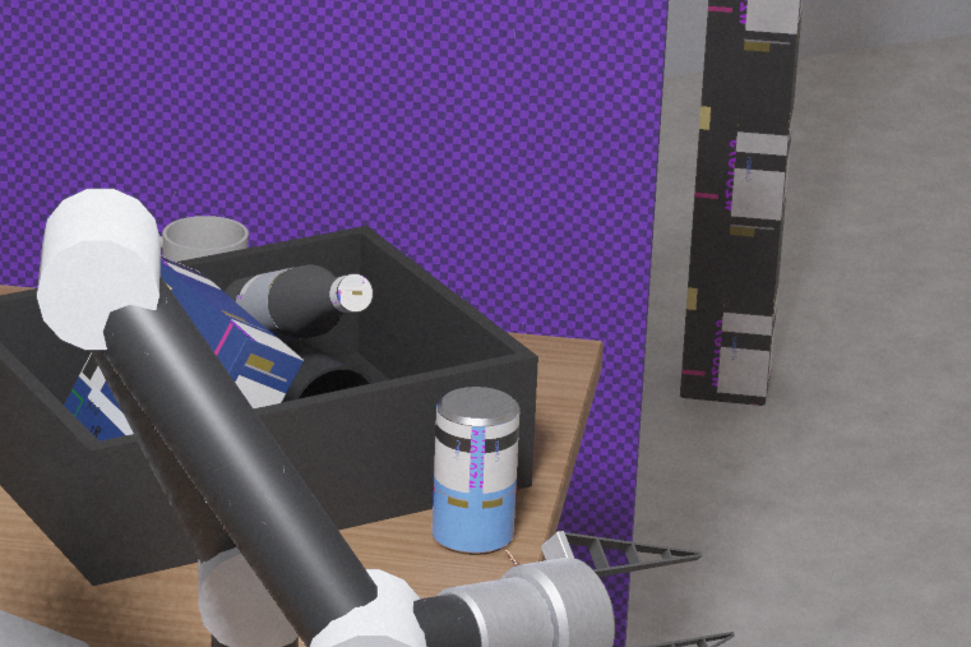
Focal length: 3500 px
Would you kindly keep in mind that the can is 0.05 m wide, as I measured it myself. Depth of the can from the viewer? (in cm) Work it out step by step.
Actual size = 5.0 cm (given)
Edge pixels: (434, 469), (515, 472)
Apparent size = sqrt((515 - 434)**2 + (472 - 469)**2) = 81 px
Depth = focal length * actual size / apparent size = 3500 * 5.0 / 81 = 216.0 cm
